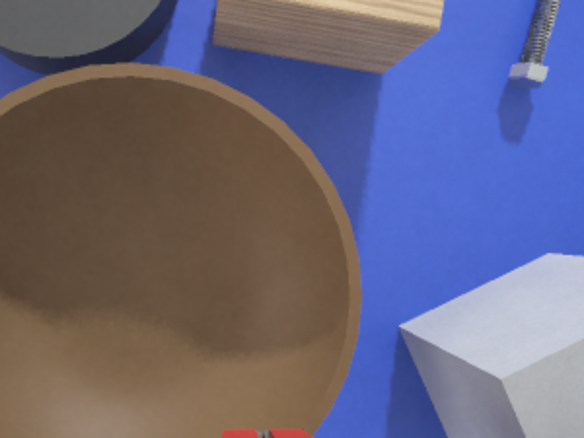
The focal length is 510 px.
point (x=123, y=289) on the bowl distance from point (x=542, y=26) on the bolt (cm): 14.3
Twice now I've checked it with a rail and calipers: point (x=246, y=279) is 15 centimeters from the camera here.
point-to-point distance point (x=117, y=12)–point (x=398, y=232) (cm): 10.2
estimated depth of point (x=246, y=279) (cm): 15
